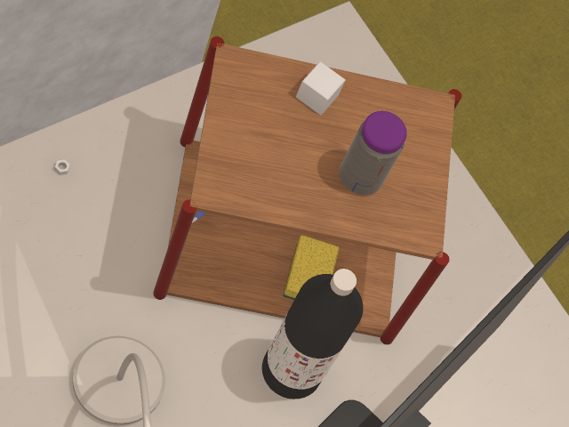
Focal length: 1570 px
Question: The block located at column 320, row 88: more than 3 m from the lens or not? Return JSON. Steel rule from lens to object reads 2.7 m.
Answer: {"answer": false}

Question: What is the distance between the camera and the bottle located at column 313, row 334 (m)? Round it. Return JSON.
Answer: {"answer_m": 2.6}

